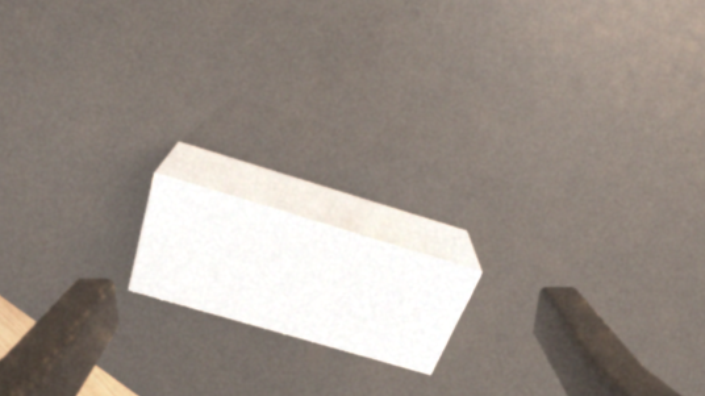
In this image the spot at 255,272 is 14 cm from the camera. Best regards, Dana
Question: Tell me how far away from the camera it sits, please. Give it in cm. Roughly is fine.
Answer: 14 cm from the camera.

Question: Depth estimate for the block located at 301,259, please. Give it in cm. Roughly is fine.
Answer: It's 14 cm away.

